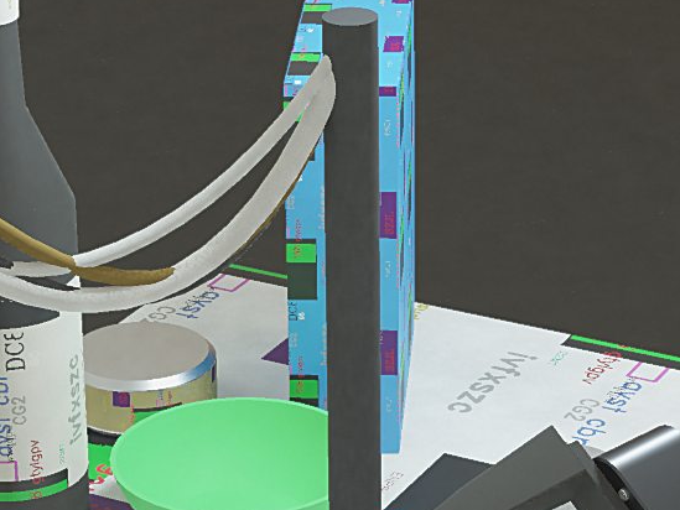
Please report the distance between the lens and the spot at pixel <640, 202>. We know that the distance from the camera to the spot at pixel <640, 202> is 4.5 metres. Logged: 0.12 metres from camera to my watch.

4.5 metres

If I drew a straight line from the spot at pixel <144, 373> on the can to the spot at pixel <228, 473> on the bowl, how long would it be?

0.1 metres

